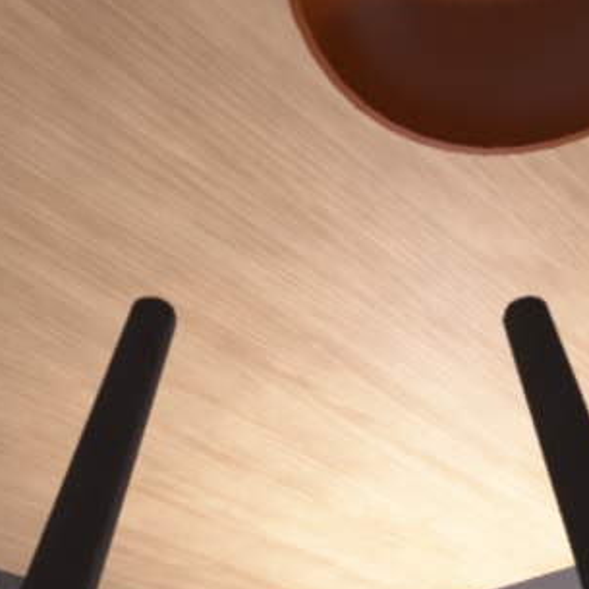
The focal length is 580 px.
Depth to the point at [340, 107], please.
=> 21.2 cm
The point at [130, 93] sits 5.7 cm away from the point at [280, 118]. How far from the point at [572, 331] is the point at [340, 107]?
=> 17.6 cm
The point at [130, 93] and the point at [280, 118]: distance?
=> 5.7 cm
